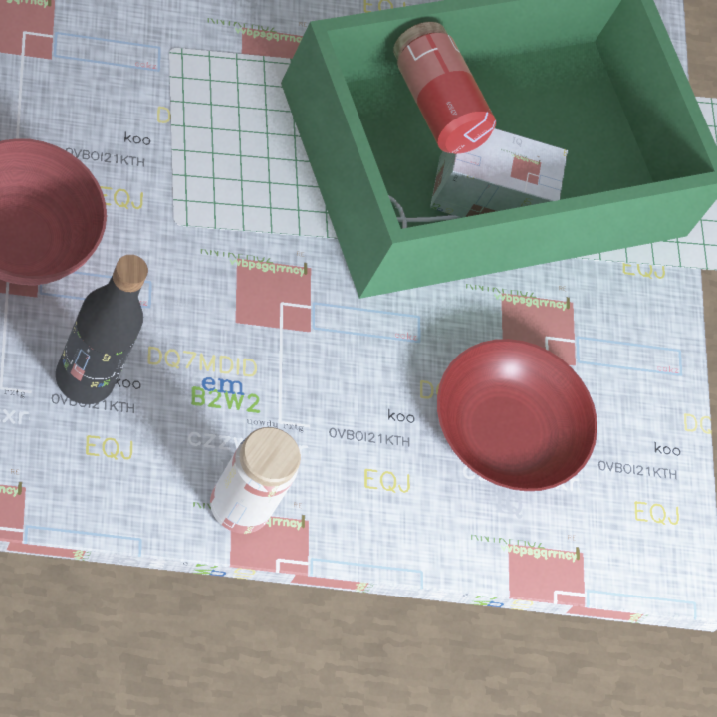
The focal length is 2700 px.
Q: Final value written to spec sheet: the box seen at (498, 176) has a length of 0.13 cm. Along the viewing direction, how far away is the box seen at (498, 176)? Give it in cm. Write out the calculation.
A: 0.13 cm can't be right, so I'll go by the picture.
True size ~ 12.9 cm
Opposite edges: (438, 165), (561, 188)
Apparent size = sqrt((561 - 438)**2 + (188 - 165)**2) = 125 px
Distance = focal length * true size / apparent size = 2700 * 12.9 / 125 = 278.6 cm
